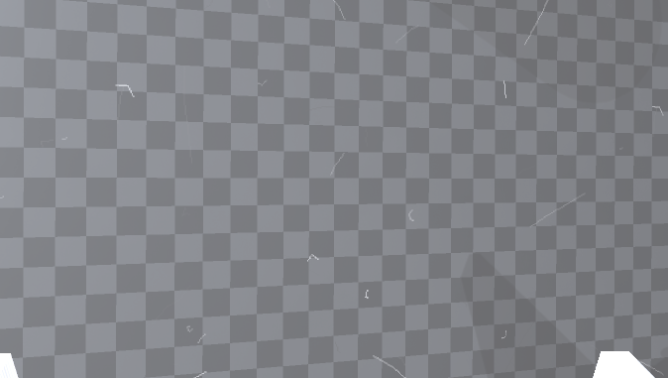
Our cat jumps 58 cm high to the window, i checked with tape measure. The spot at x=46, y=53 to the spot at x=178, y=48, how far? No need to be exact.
5 cm
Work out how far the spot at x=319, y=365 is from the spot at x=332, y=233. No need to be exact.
6 cm
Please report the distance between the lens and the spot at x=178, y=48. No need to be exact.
29 cm
